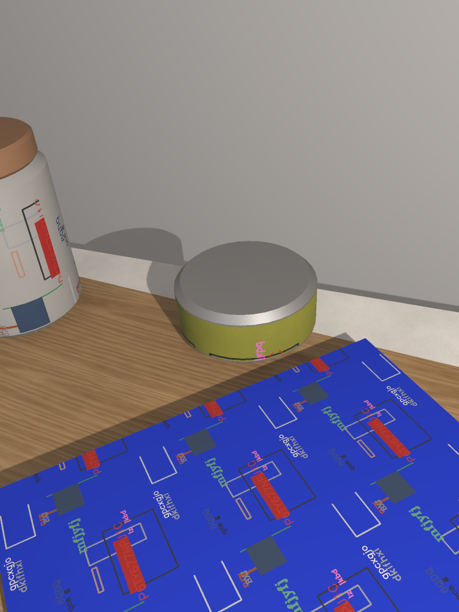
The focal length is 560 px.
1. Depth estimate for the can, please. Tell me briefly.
Close to 30.8 centimeters.
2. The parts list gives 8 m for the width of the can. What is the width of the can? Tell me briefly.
8 m can't be right. It looks like about 8 centimeters.
